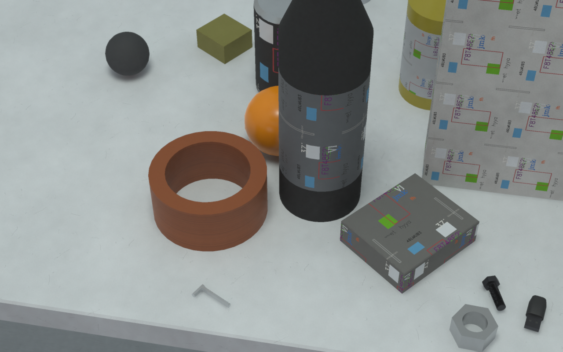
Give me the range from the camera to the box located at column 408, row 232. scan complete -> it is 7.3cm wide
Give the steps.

True span ≈ 7.3 cm, as given
Endpoints: (365, 262), (450, 200)
Span in the image = √((450 - 365)² + (262 - 200)²) = 105 px
Focal length ≈ 940 px
Depth = focal length · true span / span in the image = 940 · 7.3 / 105 = 65.4 cm
